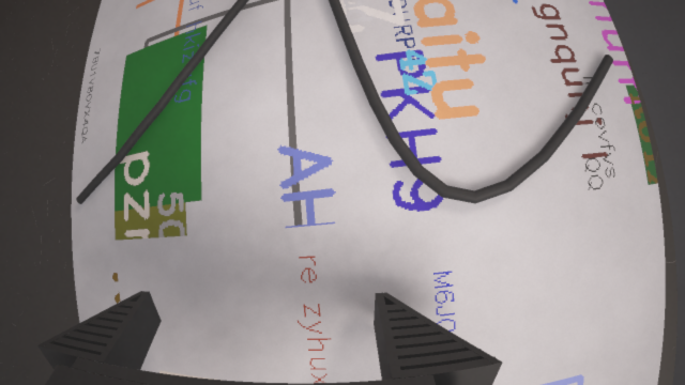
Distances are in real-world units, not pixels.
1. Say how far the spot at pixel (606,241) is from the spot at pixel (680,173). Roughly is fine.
About 19 inches apart.
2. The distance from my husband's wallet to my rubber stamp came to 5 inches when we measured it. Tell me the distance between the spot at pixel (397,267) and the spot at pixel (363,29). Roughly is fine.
Approximately 5 inches.
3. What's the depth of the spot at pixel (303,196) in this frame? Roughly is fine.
Maybe 6 inches.
